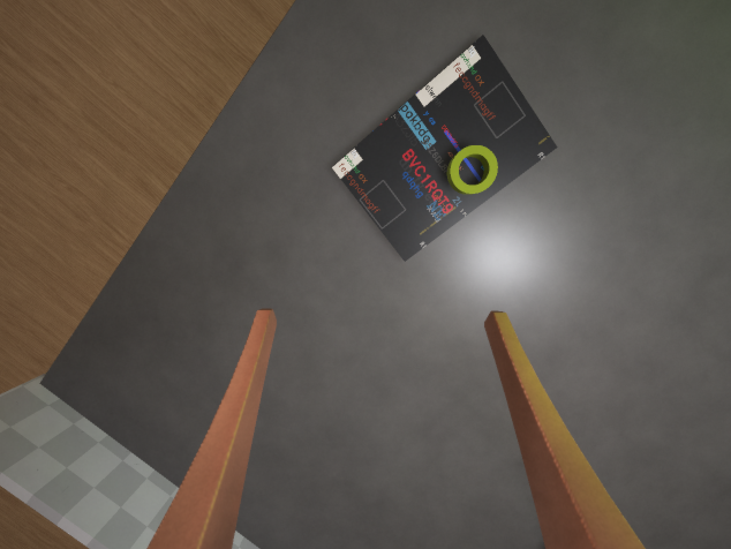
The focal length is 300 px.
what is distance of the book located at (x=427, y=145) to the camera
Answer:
33.1cm.
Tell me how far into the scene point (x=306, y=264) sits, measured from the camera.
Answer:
38cm.
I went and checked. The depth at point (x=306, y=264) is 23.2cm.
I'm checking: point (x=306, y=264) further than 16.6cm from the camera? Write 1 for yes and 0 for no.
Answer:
1
